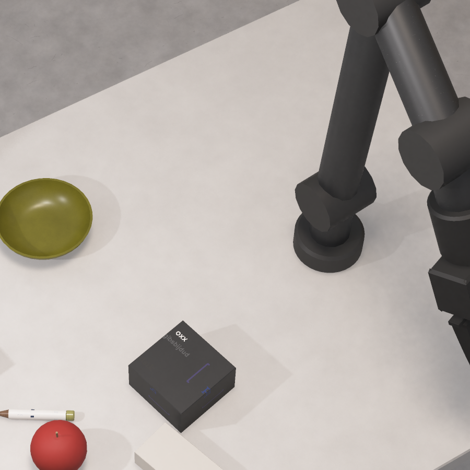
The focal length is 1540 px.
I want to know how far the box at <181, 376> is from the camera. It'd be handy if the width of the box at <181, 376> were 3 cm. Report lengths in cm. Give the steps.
Actual span ≈ 10.1 cm
Edge pixels: (152, 345), (212, 405)
Apparent span = sqrt((212 - 152)^2 + (405 - 345)^2) = 85 px
Depth = focal length * actual span / apparent span = 1540 * 10.1 / 85 = 183.0 cm
